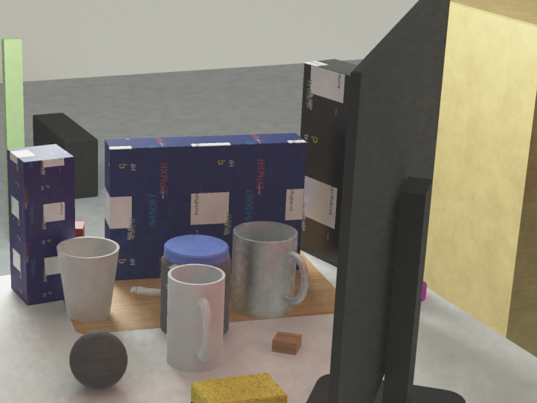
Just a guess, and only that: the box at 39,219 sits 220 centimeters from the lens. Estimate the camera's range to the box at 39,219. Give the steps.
Actual size ≈ 8.9 cm
Edge pixels: (9, 226), (75, 224)
Apparent size = sqrt((75 - 9)^2 + (226 - 224)^2) = 66 px
Focal length ≈ 1230 px
Depth = focal length * actual size / apparent size = 1230 * 8.9 / 66 = 165.9 cm
